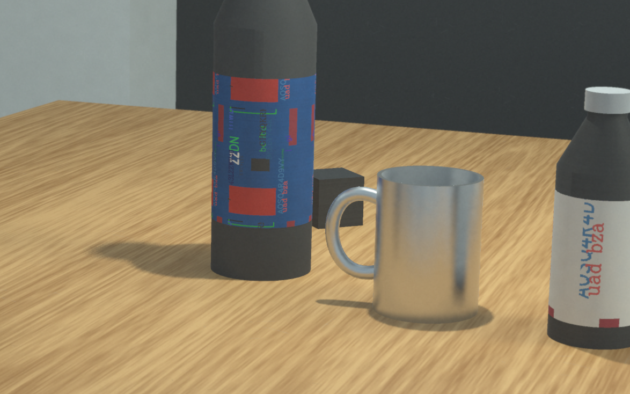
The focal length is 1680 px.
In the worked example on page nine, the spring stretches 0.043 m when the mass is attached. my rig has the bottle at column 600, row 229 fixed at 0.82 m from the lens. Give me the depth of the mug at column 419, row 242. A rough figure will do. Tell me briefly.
That's 0.86 m.
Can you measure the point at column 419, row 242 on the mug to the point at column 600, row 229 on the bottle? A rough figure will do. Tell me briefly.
Straight line: 0.1 m.
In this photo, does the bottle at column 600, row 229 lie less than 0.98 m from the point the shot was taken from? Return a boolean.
True
